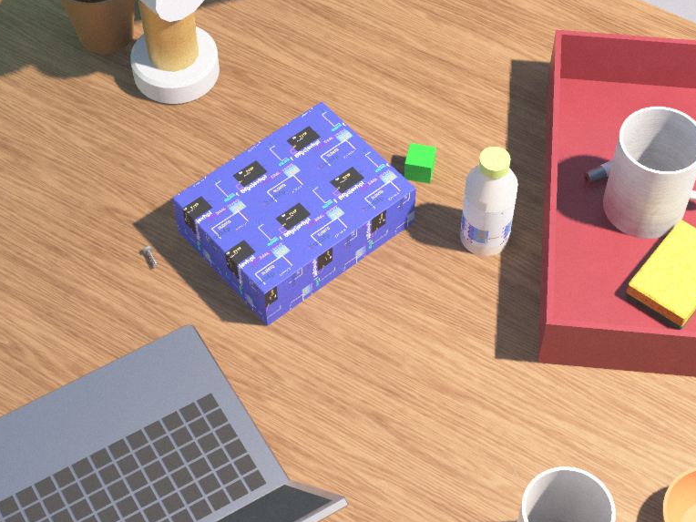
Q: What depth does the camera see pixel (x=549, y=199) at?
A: Approximately 1.42m
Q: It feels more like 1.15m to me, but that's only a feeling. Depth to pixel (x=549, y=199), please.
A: Approximately 1.42m
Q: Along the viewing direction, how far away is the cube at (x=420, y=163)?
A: Approximately 1.5m
